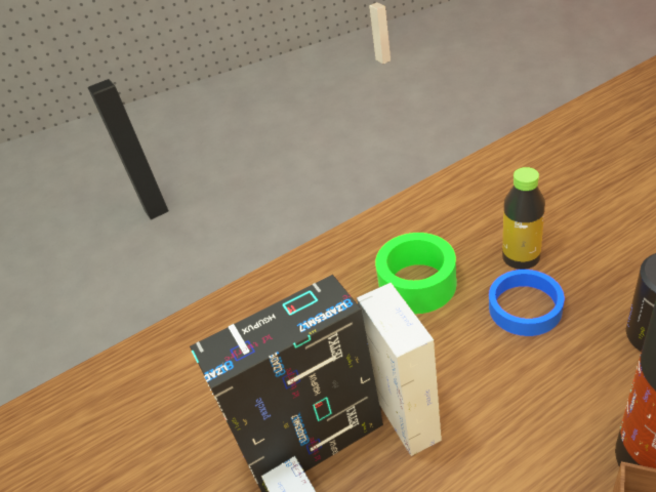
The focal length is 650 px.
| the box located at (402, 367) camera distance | 23.3 in. |
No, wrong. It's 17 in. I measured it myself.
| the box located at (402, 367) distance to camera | 17 in. |
